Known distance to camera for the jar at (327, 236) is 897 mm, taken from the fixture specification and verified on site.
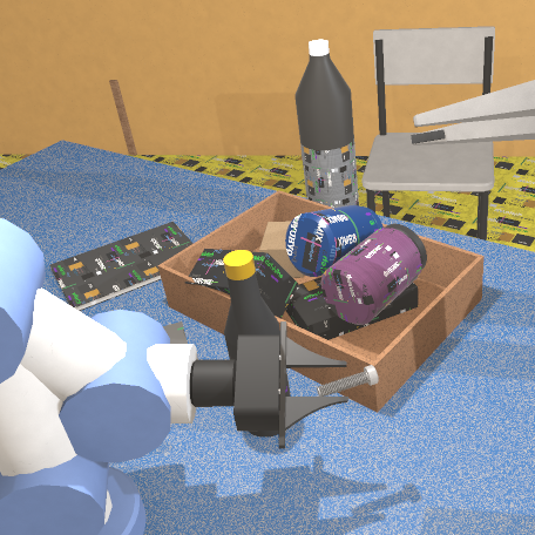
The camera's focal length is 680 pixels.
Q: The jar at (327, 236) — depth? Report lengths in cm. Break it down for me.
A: Distance ≈ 89.7 cm (your figure)
So the depth is 89.7 cm.
